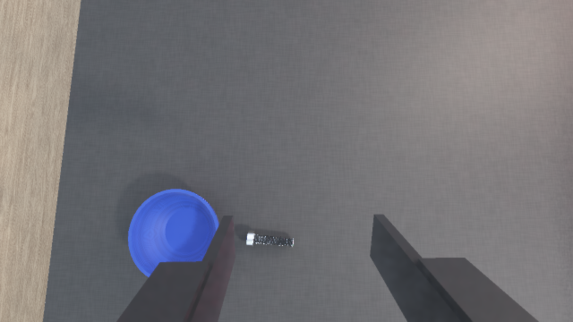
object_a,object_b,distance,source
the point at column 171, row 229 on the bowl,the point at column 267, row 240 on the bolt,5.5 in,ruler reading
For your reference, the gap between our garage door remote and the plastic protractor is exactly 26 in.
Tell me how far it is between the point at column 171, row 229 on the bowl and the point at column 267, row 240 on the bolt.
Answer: 5.5 in
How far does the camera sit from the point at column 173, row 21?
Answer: 15.8 in
